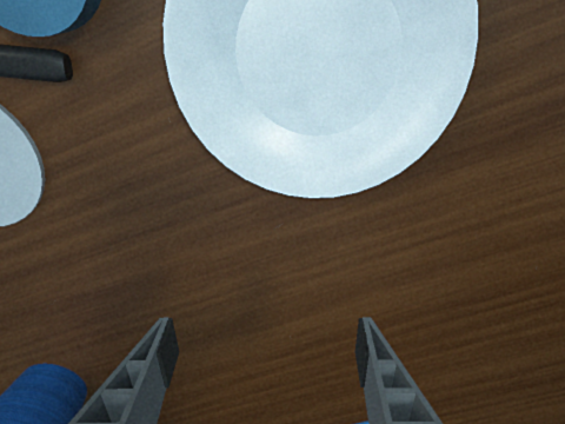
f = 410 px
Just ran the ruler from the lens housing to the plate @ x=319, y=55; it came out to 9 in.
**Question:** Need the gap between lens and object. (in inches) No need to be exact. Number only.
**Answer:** 9

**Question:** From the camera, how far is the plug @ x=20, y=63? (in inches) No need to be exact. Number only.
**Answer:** 9

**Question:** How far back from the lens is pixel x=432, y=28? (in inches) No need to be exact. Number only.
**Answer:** 8

